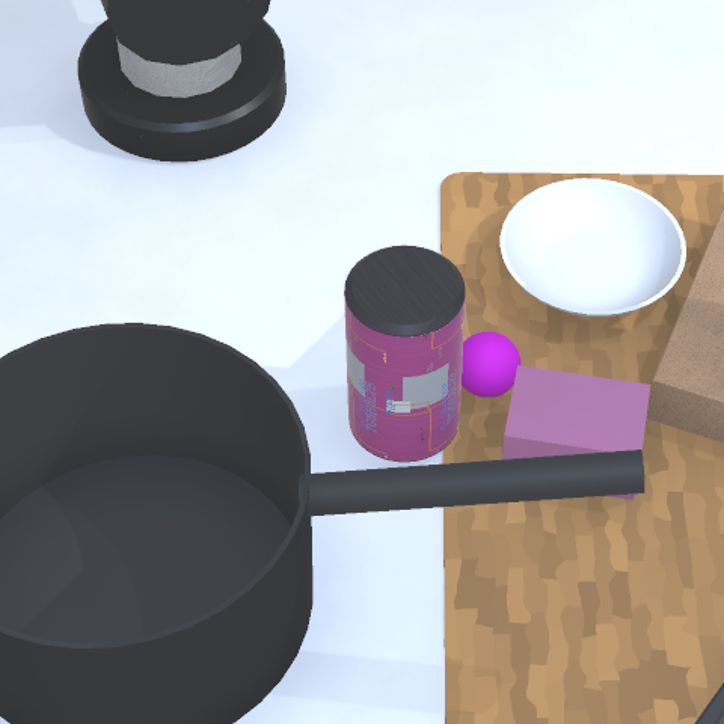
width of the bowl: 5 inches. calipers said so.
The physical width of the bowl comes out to 5 inches.
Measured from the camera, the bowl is 49.6 inches away.
